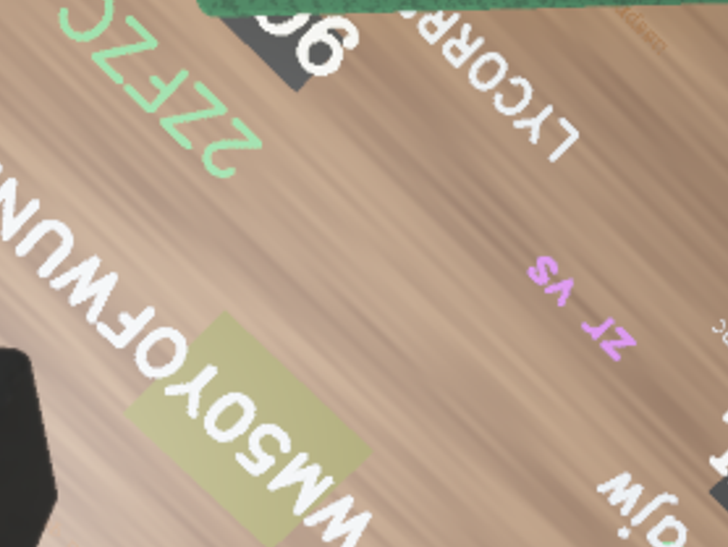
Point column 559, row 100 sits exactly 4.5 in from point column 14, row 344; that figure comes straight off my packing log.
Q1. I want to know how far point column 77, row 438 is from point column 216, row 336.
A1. 1.4 in

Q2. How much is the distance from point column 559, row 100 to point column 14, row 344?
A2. 4.5 in

